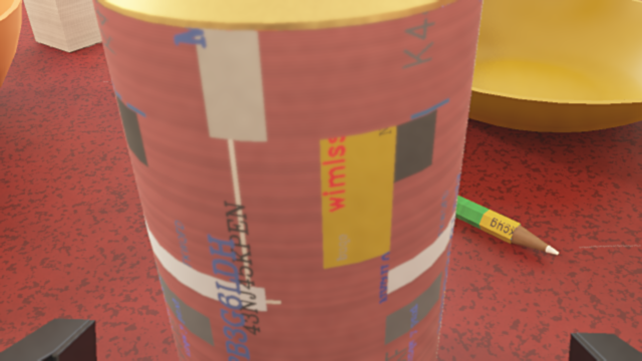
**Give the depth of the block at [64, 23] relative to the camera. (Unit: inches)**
15 in.

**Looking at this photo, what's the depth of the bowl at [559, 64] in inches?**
14 in.

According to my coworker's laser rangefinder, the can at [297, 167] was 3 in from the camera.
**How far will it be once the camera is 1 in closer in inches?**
2 in.

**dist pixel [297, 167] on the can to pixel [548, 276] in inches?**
5 in.

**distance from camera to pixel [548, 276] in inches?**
7 in.

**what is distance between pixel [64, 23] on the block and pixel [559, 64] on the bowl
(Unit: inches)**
12 in.

